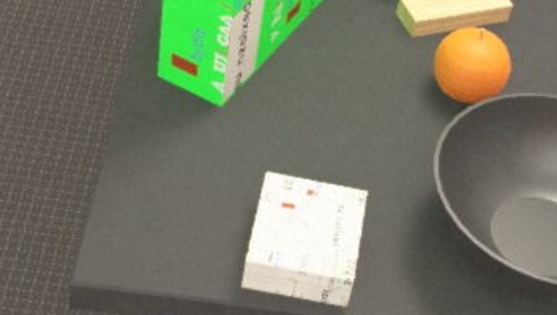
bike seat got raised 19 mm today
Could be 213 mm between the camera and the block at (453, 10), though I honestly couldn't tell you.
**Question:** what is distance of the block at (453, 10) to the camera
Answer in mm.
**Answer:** 1071

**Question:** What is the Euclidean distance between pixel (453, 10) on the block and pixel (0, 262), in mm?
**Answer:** 973

